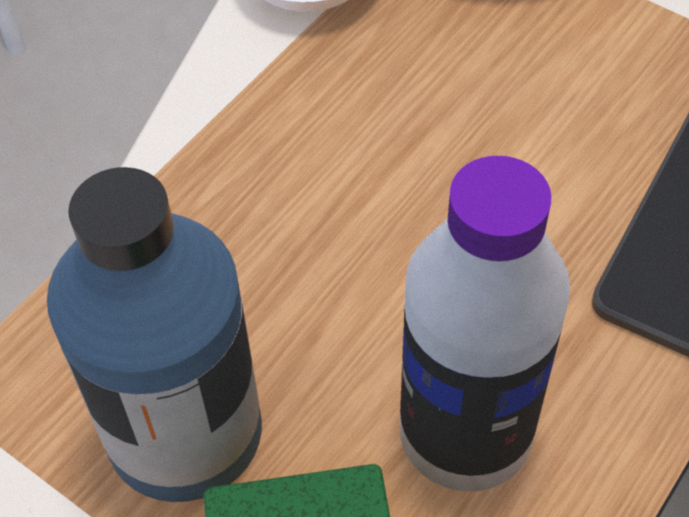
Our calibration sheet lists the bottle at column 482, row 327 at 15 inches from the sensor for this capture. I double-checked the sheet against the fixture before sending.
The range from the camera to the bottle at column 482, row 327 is 15 inches.
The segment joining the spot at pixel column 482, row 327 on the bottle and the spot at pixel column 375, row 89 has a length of 10 inches.
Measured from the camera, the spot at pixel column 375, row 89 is 24 inches away.
